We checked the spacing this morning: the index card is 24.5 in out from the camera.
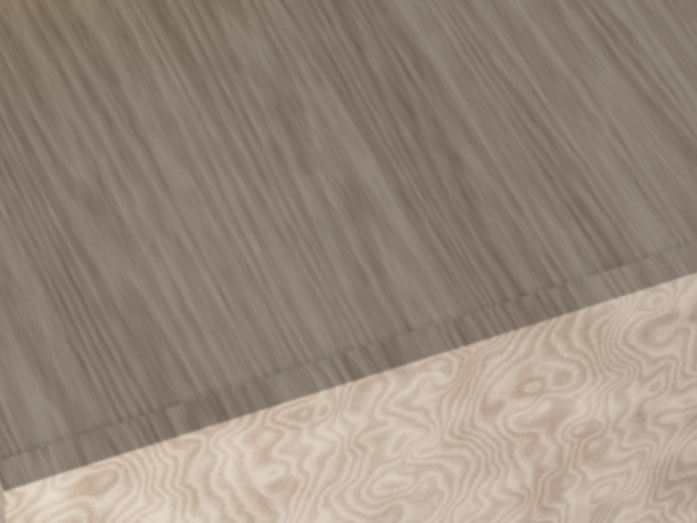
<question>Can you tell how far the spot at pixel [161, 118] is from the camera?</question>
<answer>Roughly 34.2 in.</answer>
